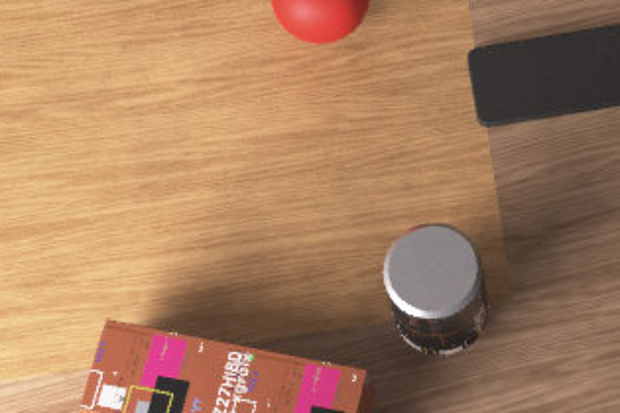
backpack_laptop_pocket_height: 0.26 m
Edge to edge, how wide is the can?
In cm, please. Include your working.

Distance from the camera ~ 170.2 cm
Edges: (389, 298), (482, 280)
Apparent size = sqrt((482 - 389)**2 + (298 - 280)**2) = 95 px
Focal length ~ 2310 px
Actual size = distance from the camera * apparent size / focal length = 170.2 * 95 / 2310 = 7.0 cm
